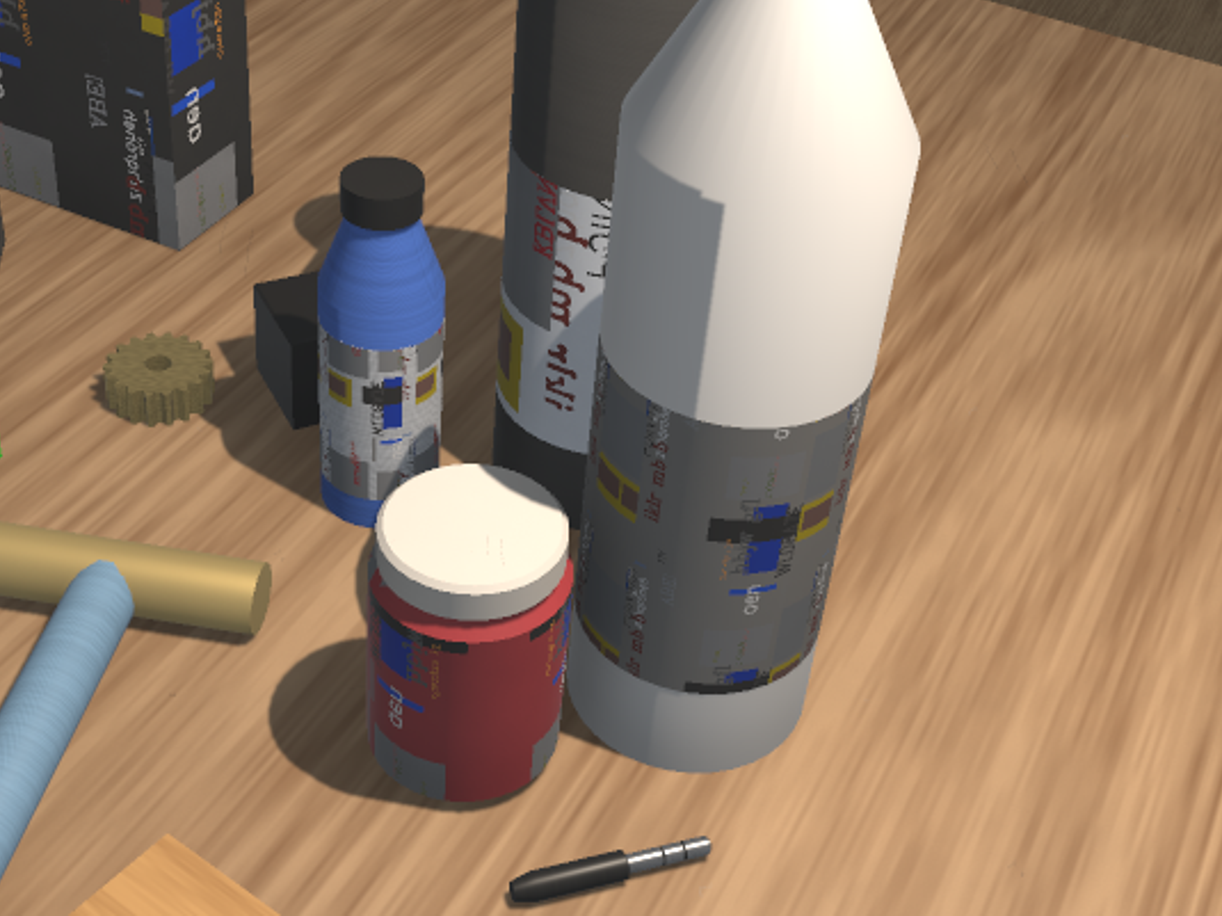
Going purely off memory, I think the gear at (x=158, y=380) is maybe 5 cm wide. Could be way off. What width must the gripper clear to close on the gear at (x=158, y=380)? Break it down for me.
Distance from the camera ~ 75.1 cm
Endpoints: (105, 386), (214, 374)
Apparent size = sqrt((214 - 105)**2 + (386 - 374)**2) = 110 px
Focal length ~ 1810 px
True size = distance from the camera * apparent size / focal length = 75.1 * 110 / 1810 = 4.6 cm
